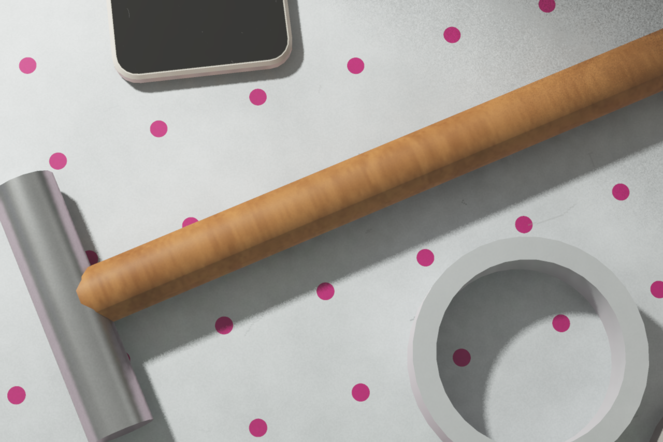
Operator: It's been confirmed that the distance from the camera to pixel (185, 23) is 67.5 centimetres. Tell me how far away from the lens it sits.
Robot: 67.5 centimetres
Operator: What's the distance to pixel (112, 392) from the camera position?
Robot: 61.8 centimetres
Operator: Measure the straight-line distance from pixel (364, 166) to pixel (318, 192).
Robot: 2.5 centimetres
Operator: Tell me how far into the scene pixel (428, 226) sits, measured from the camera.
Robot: 66.9 centimetres
